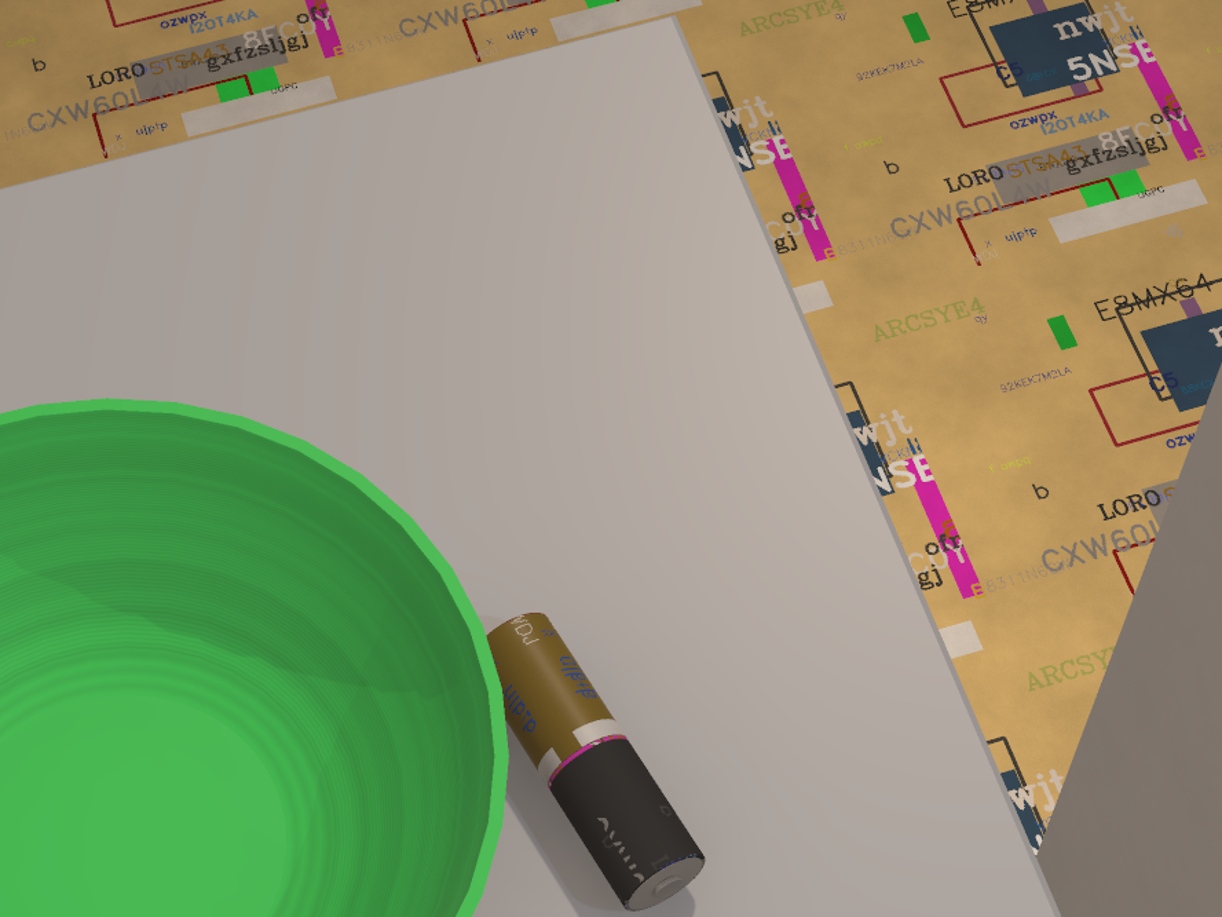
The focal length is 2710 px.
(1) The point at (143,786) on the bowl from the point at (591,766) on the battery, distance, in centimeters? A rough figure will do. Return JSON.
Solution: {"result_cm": 10}
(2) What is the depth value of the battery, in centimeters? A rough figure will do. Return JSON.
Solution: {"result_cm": 60}
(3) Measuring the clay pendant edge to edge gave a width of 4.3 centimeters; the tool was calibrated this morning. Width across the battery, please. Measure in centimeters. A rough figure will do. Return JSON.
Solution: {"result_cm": 2}
